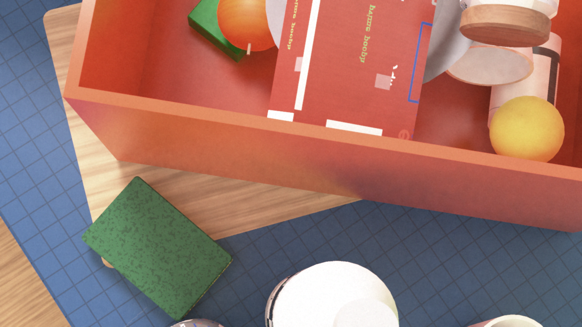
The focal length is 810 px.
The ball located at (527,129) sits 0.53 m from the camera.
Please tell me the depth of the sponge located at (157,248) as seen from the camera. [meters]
The distance between the lens and the sponge located at (157,248) is 0.57 m.
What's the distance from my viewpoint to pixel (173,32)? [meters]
Pixel (173,32) sits 0.62 m from the camera.
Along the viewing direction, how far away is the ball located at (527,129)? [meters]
The camera is separated from the ball located at (527,129) by 0.53 m.
